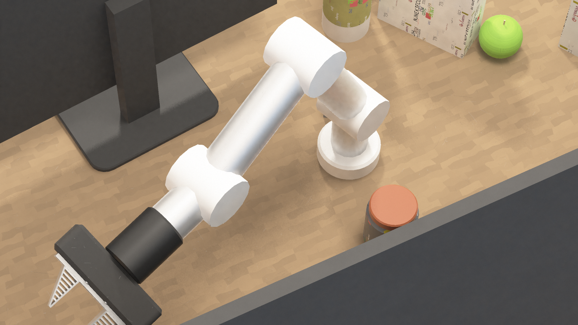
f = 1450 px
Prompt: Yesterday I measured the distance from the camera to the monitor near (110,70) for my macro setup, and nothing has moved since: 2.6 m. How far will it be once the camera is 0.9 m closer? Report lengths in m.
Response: That comes to 1.7 m.

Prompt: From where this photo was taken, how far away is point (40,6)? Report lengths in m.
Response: Point (40,6) sits 2.3 m from the camera.

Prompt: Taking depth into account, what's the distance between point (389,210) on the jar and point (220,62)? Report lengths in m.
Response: Taking depth into account, point (389,210) on the jar and point (220,62) are 0.5 m apart.

